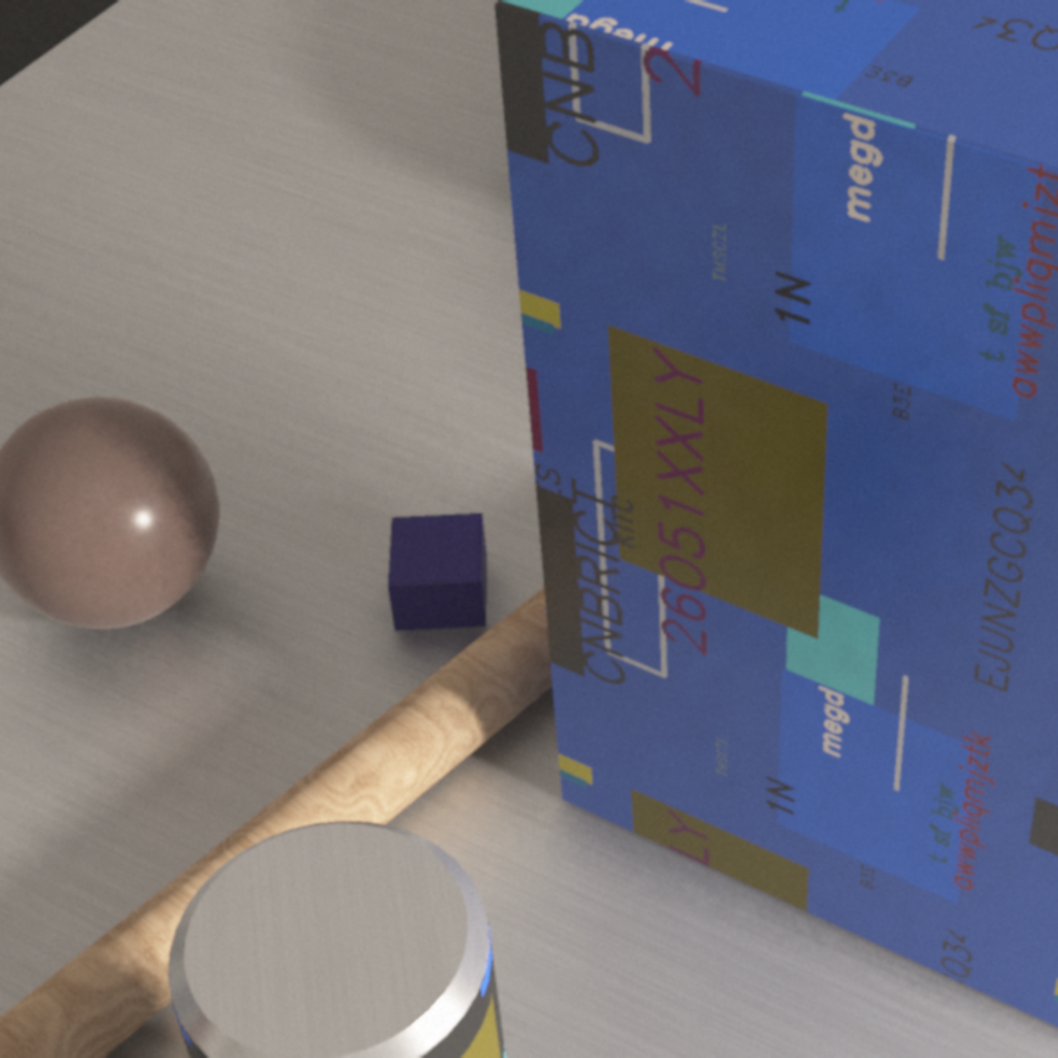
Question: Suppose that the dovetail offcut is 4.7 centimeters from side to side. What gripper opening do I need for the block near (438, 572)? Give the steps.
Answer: Distance ≈ 66.4 cm
Opposite edges: (389, 574), (487, 569)
Size in the image = √((487 - 389)² + (574 - 569)²) = 98 px
Focal length ≈ 2190 px
Real size = distance · size in the image / focal length = 66.4 · 98 / 2190 = 3.0 cm
